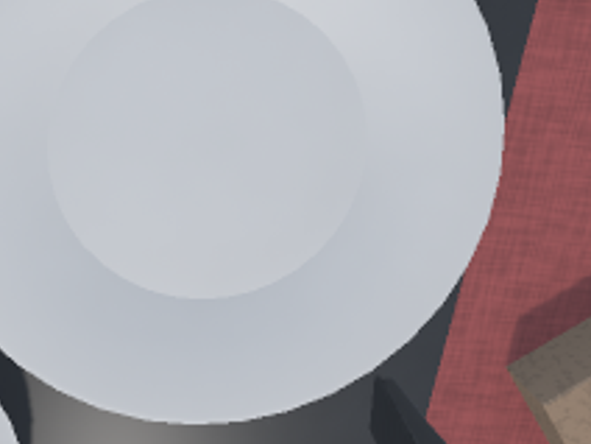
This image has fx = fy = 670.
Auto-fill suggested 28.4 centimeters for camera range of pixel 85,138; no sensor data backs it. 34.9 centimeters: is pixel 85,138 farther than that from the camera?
Nope
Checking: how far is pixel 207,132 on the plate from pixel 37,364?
Close to 10.7 centimeters.
